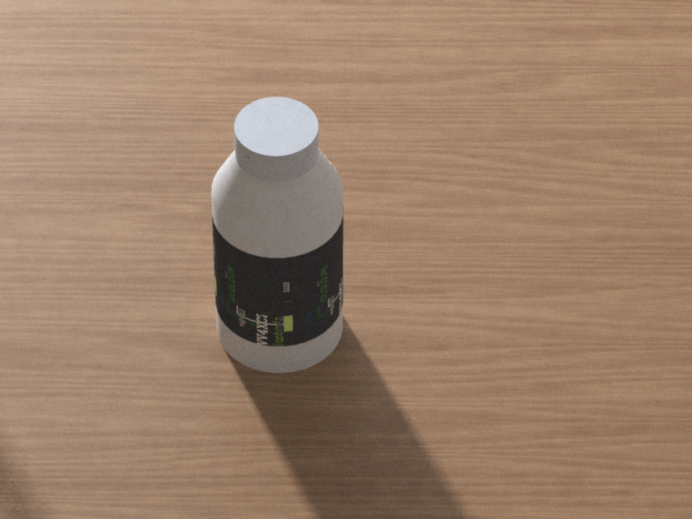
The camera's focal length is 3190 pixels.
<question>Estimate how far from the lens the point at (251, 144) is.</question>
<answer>112.7 cm.</answer>
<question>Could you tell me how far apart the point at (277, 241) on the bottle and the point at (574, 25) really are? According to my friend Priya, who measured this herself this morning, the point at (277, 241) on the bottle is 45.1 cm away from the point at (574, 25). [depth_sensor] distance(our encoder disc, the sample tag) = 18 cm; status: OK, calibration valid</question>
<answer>45.1 cm.</answer>
